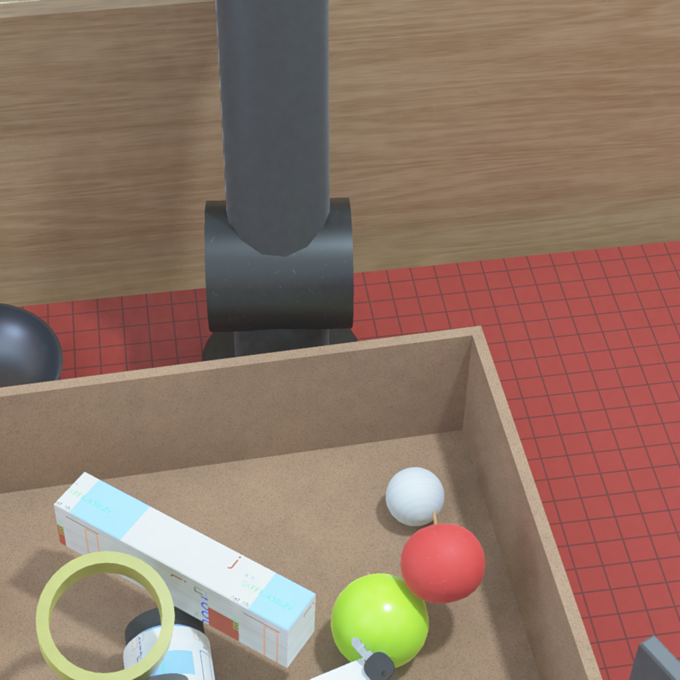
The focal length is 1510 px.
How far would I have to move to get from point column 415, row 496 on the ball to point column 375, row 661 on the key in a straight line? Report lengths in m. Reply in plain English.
About 0.16 m, straight-line.

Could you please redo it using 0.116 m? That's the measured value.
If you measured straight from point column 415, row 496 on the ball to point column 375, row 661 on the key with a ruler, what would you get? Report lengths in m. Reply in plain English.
0.116 m

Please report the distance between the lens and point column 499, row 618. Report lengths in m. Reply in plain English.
That's 0.838 m.

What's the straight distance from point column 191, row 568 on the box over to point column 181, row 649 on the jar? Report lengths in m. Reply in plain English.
I get 0.043 m.

